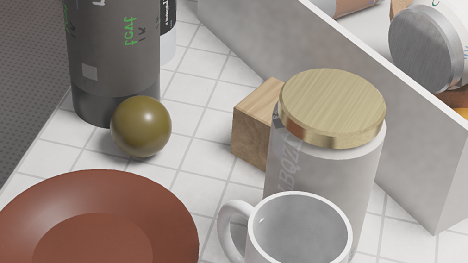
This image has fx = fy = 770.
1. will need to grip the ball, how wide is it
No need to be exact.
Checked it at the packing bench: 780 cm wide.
About 6 cm, going by the photo. Is 780 cm a typo?
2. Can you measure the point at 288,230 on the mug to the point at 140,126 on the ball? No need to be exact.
Approx. 18 cm.
